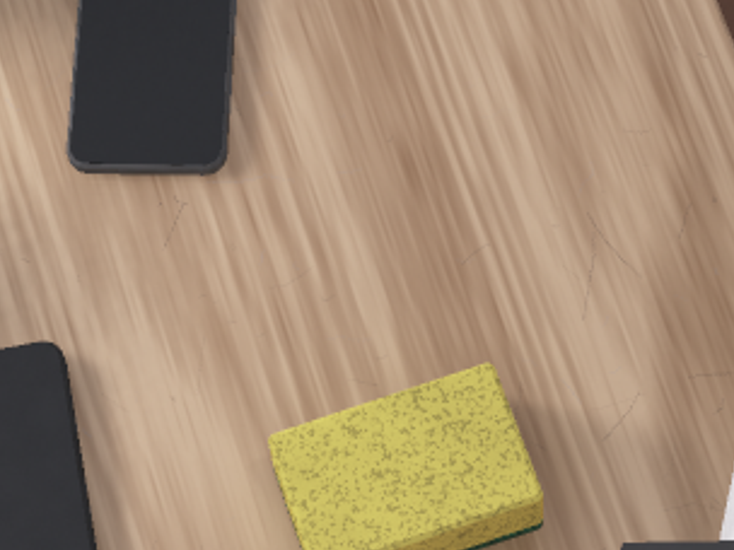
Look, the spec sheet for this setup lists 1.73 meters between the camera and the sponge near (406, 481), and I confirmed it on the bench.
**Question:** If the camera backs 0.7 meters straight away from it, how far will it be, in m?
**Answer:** 2.43

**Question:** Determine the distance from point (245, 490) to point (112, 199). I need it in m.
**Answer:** 0.19

